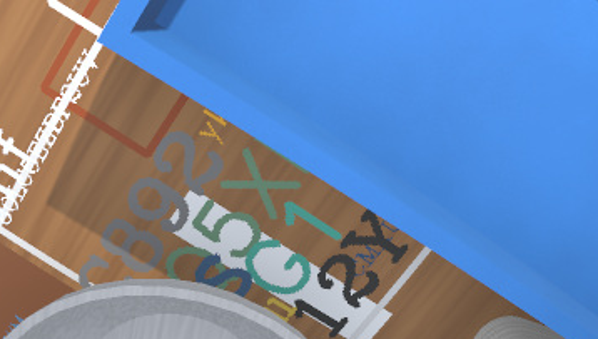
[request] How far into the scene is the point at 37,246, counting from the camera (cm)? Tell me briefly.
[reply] The point at 37,246 sits about 20.5 cm away.
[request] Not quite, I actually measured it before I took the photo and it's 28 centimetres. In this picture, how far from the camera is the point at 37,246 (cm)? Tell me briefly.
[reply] The stated value is 28 cm.
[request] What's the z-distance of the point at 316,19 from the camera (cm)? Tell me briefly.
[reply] The depth is 25.4 cm.
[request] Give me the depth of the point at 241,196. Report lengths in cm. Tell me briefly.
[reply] It's 27.9 cm away.
